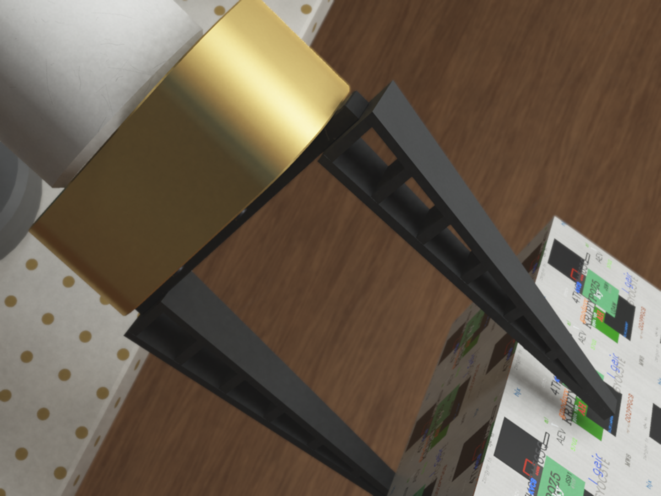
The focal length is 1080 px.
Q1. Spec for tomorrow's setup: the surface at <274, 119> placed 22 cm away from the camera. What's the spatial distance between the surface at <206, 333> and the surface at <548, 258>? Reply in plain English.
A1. 13 cm or so.

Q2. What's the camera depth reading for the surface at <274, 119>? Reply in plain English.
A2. About 30 cm from the camera.

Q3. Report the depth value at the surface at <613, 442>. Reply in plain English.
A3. The depth is 35 cm.

